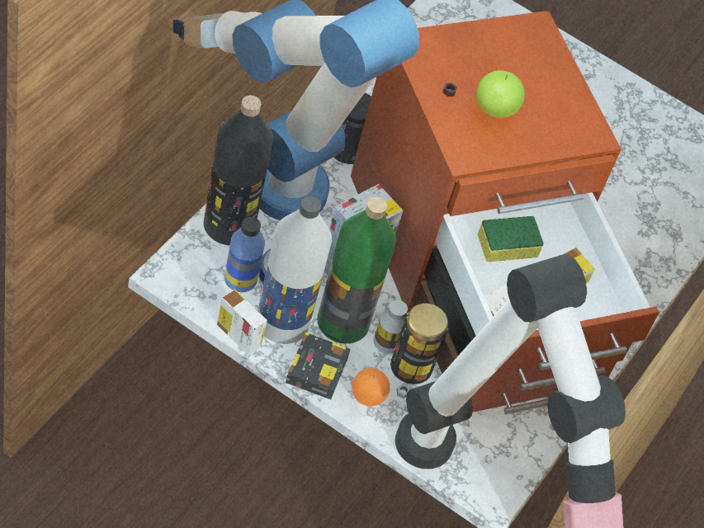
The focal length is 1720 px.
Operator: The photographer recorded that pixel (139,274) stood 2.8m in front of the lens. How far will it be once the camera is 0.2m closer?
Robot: 2.6m
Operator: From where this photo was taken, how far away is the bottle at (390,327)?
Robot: 2.73m
